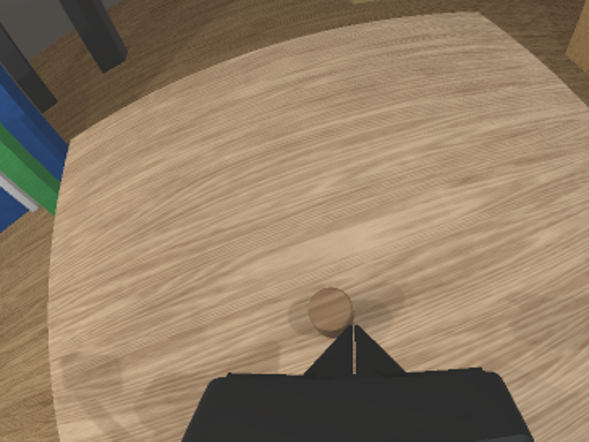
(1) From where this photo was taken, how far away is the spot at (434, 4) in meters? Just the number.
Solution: 1.75
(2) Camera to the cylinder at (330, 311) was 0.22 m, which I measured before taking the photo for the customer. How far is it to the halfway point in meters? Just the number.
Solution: 0.11
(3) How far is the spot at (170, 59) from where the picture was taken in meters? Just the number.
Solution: 1.8
